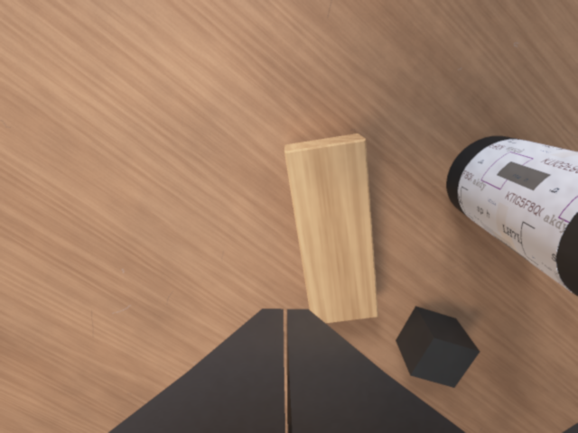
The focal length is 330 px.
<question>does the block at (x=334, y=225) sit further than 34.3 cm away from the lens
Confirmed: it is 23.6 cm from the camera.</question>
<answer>nope</answer>
